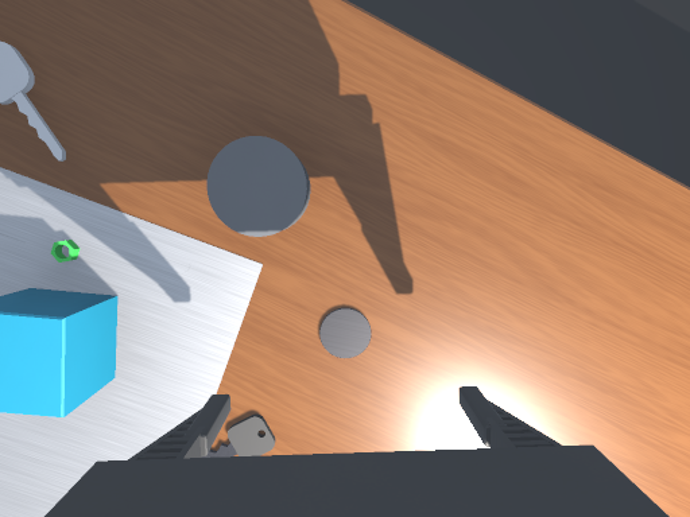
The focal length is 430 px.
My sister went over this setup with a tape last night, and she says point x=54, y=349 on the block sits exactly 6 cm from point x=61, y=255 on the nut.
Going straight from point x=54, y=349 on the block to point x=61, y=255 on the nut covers 6 cm.
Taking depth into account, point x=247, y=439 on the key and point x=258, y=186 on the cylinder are 14 cm apart.
